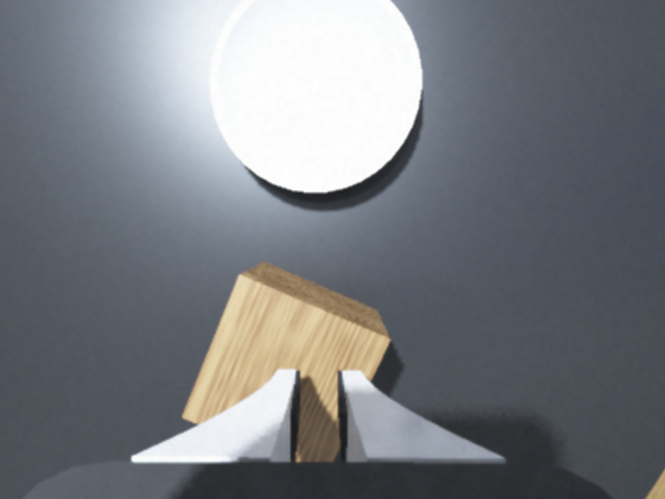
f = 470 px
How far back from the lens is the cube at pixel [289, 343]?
15.8 centimeters

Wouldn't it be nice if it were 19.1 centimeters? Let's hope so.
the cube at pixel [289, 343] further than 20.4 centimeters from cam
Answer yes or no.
no

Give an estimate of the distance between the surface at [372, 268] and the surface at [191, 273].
8.3 centimeters

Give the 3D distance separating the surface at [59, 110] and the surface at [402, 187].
15.6 centimeters

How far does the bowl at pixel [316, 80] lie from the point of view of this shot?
20.5 centimeters

